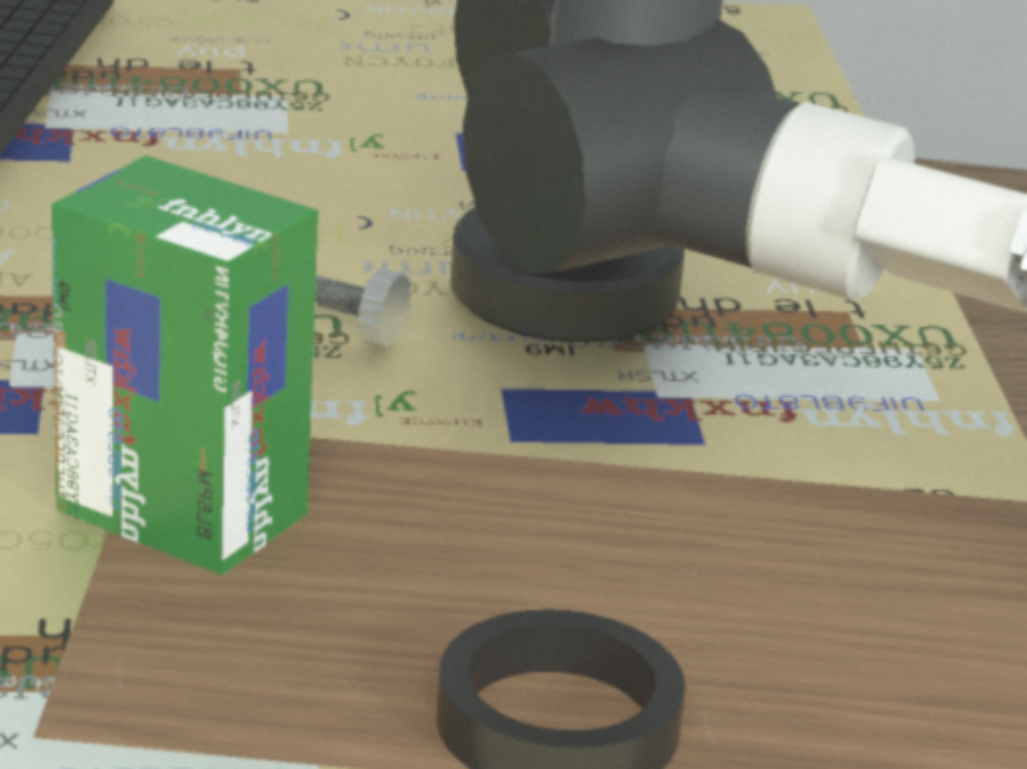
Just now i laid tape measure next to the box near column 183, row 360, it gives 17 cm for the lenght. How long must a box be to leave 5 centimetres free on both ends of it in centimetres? 27 centimetres.
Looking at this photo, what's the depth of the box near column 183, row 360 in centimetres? 119.6 centimetres.
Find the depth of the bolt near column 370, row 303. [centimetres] 141.4 centimetres.
